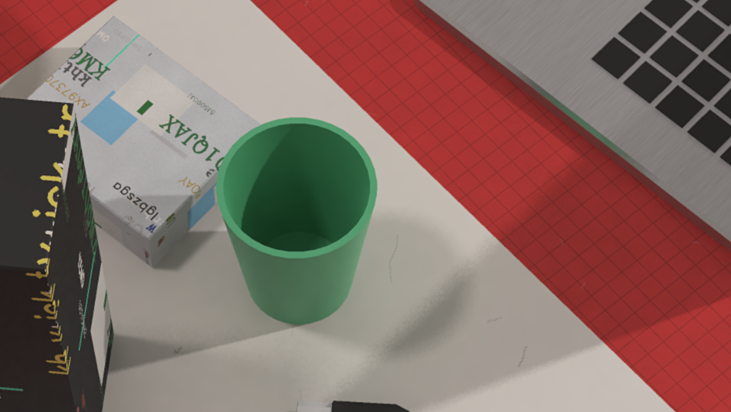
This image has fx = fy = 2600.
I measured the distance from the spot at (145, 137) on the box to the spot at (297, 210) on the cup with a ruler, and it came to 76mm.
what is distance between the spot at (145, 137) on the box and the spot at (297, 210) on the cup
76mm
